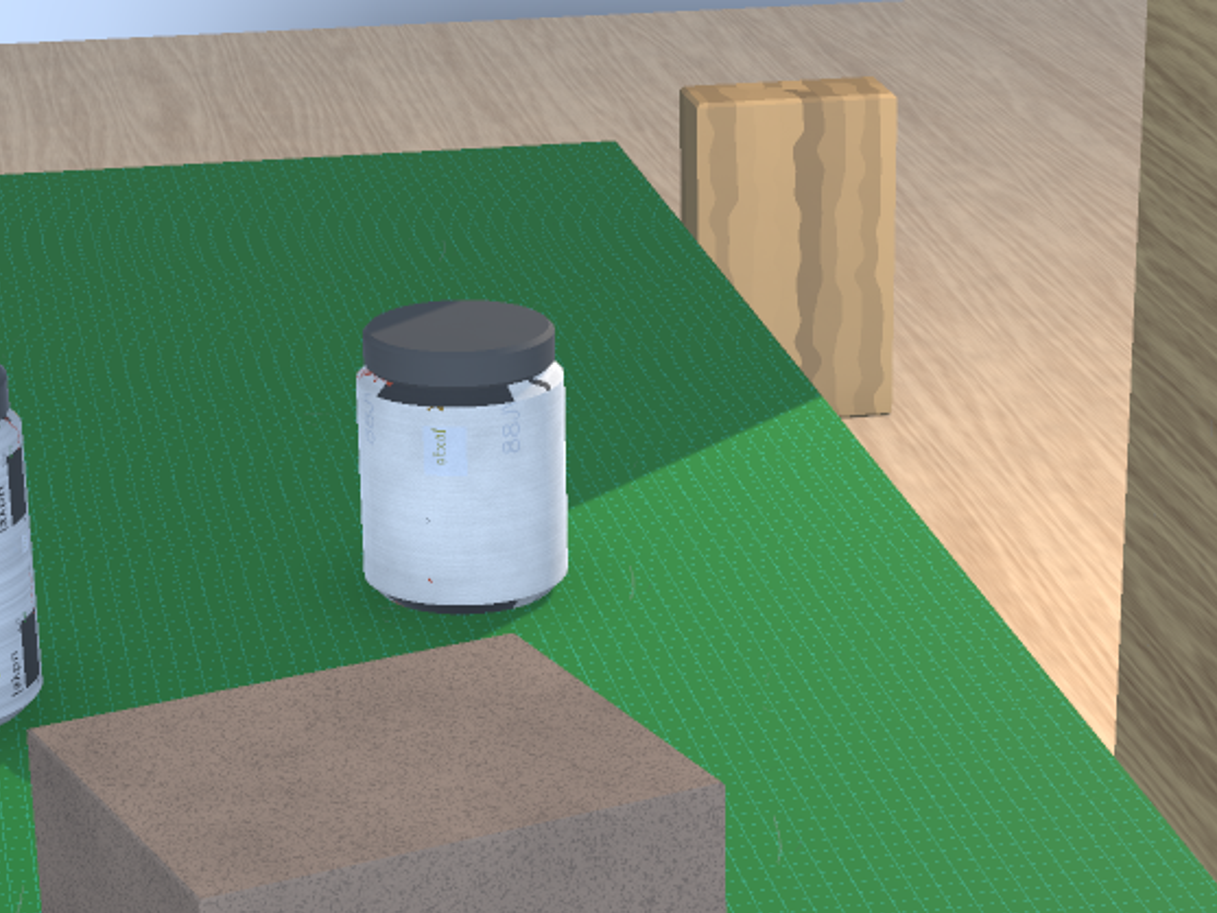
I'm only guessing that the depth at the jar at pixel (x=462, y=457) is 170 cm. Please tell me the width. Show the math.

Depth ≈ 141.2 cm
Edge pixels: (360, 458), (565, 454)
Size in the image = √((565 − 360)² + (458 − 454)²) = 205 px
Focal length ≈ 3710 px
True size = depth × size in the image ÷ focal length = 141.2 × 205 ÷ 3710 = 7.8 cm
